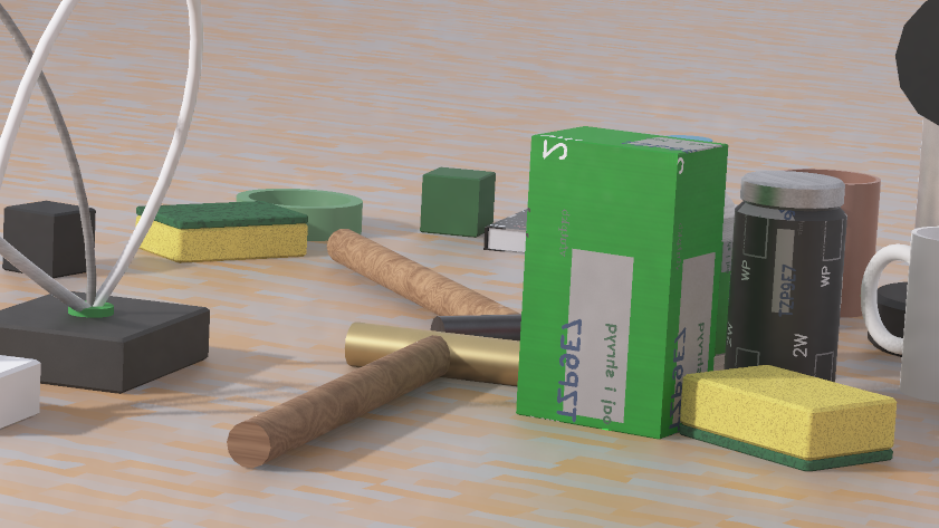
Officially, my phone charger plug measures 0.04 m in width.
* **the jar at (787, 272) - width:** 0.06 m
